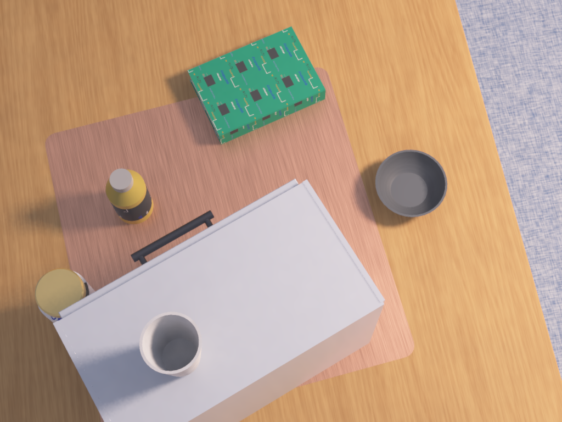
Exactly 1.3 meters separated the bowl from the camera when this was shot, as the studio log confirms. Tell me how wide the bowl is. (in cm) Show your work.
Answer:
Distance = 130.0 cm, as given
Edges: (375, 183), (447, 183)
Apparent size = 447 - 375 = 72 px
Focal length ~ 930 px
Actual size = distance * apparent size / focal length = 130.0 * 72 / 930 = 10.1 cm
